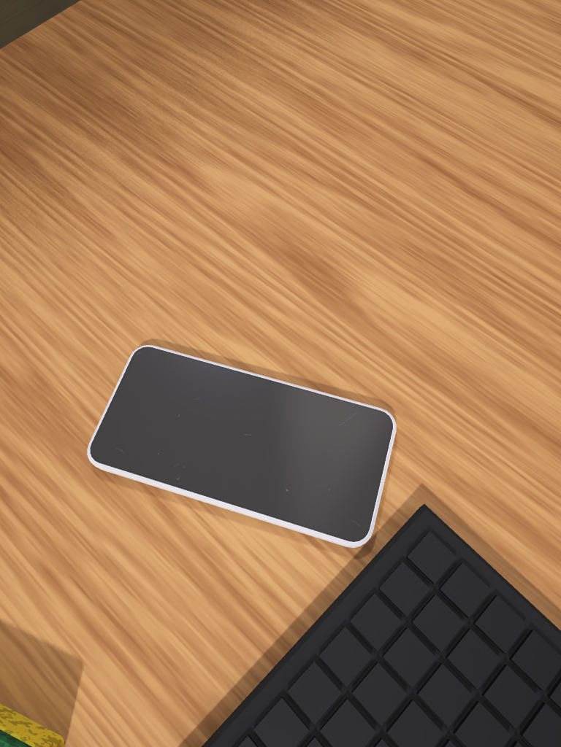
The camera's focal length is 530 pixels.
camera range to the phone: 0.27 meters
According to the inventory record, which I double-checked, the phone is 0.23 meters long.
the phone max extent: 0.23 meters
